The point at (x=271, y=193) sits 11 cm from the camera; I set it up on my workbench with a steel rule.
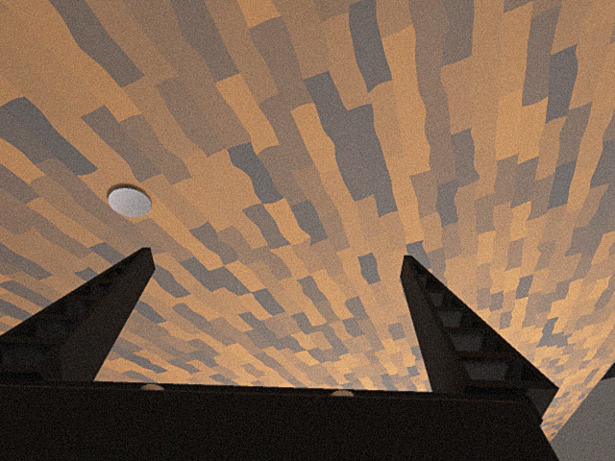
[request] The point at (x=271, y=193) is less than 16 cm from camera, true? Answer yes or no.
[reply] yes
